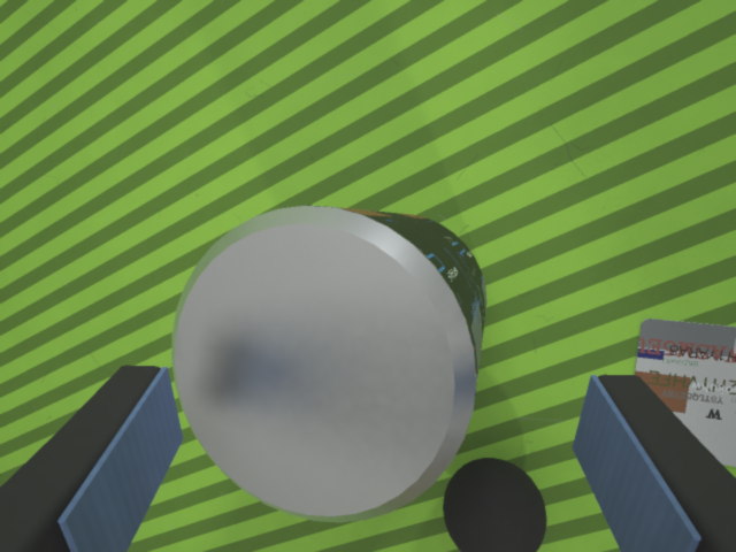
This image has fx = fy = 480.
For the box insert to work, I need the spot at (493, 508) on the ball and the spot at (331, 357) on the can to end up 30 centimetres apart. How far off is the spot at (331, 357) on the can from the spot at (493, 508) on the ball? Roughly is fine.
11 centimetres

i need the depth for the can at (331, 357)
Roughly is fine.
10 centimetres

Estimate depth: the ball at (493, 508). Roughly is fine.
17 centimetres

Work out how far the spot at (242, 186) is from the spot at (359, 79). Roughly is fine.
7 centimetres

